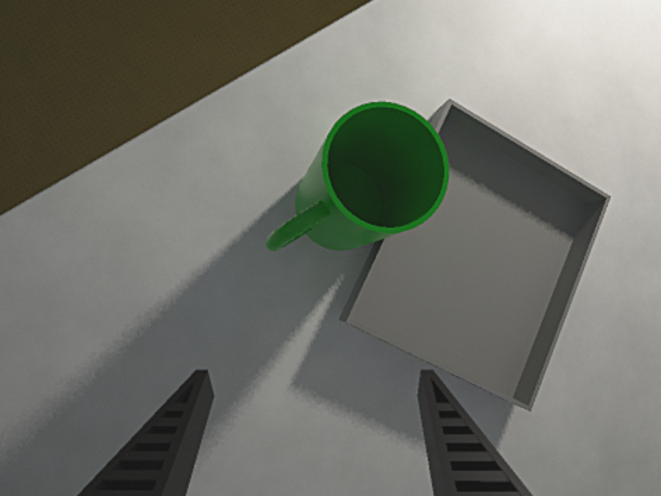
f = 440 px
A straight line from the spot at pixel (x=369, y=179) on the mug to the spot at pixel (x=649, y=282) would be 28.2 centimetres long.
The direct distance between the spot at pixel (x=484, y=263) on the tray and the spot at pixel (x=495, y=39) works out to 20 centimetres.
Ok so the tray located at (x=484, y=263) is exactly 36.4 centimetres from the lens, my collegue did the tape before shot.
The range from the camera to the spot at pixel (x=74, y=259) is 30.5 centimetres.
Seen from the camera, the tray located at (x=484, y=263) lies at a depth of 36.4 centimetres.
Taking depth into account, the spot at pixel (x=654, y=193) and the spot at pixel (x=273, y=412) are 40 centimetres apart.
